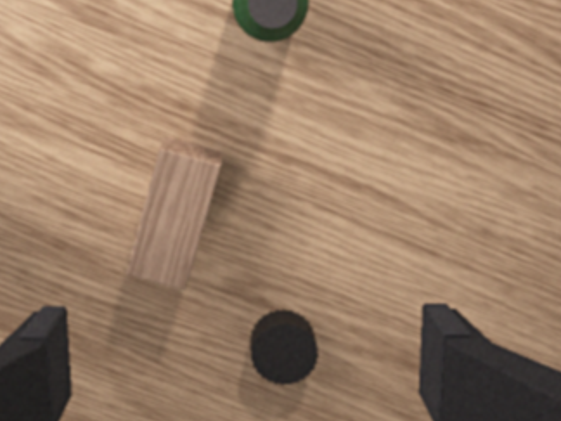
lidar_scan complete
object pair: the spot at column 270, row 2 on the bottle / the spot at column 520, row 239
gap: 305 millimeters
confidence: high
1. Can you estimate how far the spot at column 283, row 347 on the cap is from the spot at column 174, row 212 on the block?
151 millimeters
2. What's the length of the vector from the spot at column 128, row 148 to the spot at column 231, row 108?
89 millimeters
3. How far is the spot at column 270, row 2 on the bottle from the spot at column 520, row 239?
305 millimeters
